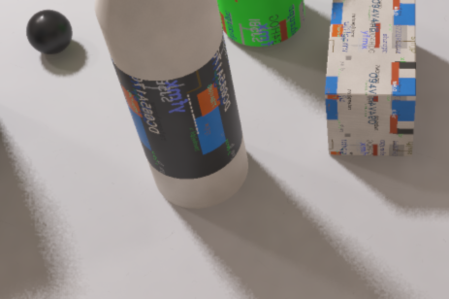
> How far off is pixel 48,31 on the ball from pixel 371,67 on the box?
29.5 cm
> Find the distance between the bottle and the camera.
Looks like 51.4 cm.
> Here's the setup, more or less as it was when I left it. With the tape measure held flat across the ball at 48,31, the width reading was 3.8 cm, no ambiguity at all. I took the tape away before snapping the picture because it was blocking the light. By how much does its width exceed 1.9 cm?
That comes to 1.9 cm.
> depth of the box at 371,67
The depth is 63.2 cm.
